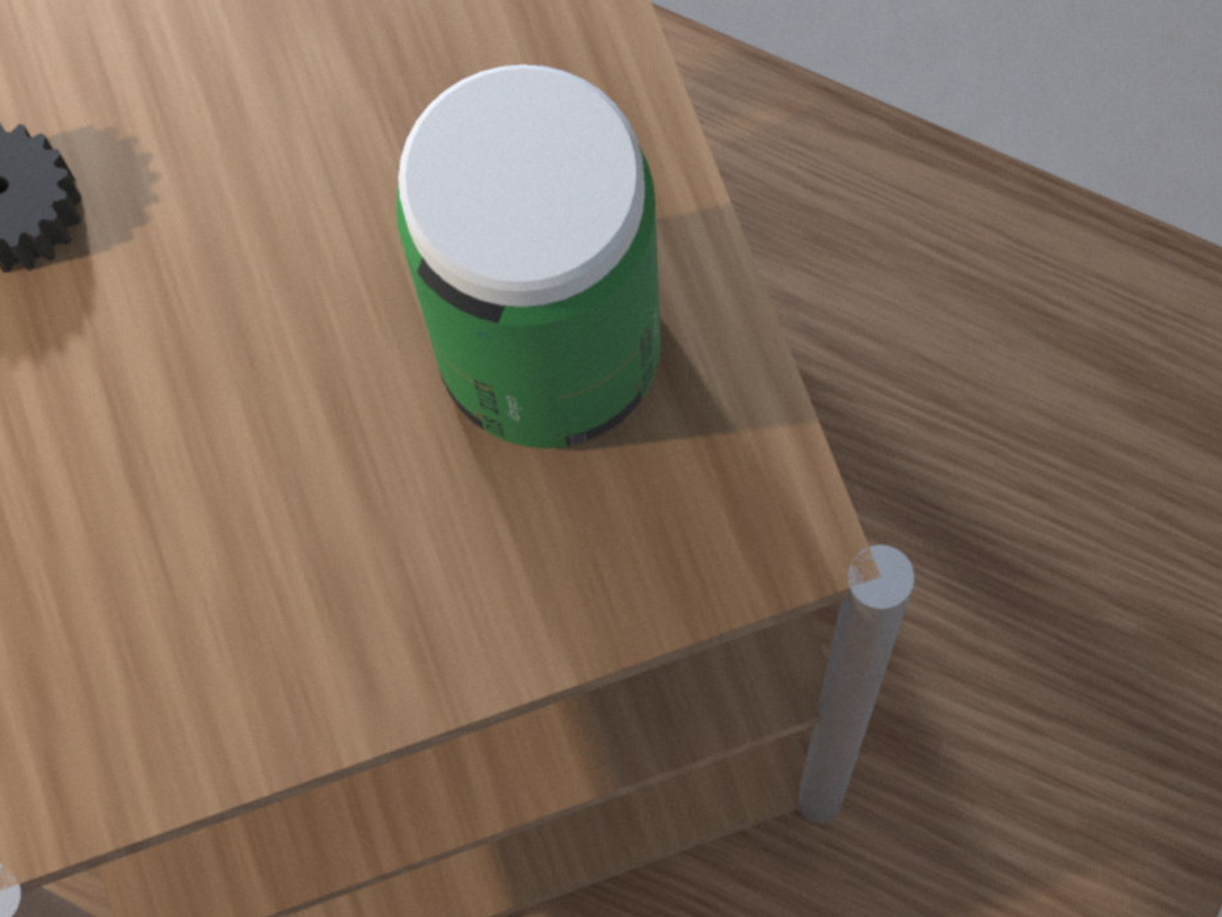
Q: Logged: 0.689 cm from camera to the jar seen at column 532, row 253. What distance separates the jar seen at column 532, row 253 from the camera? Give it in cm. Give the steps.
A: 0.689 cm can't be right, so I'll go by the picture.
Physical span ≈ 6.9 cm
Opposite edges: (408, 261), (656, 252)
Span in pixels = √((656 - 408)² + (261 - 252)²) = 248 px
Focal length ≈ 2470 px
Distance from the camera = focal length · physical span / span in pixels = 2470 · 6.9 / 248 = 68.7 cm
